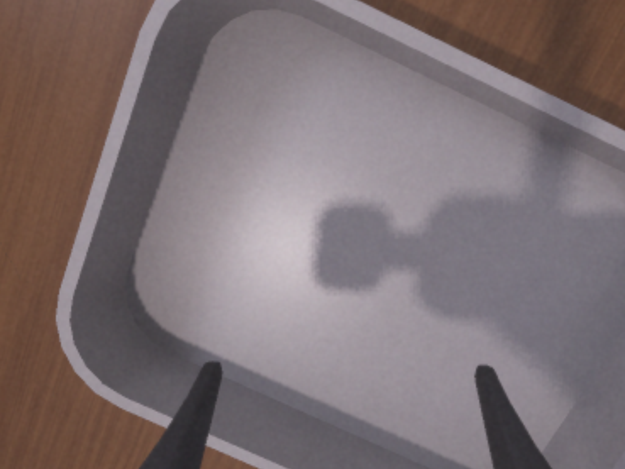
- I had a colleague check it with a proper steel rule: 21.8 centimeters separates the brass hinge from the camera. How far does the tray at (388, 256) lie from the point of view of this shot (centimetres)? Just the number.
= 21.4
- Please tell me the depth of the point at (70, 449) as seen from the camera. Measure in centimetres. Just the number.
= 26.3
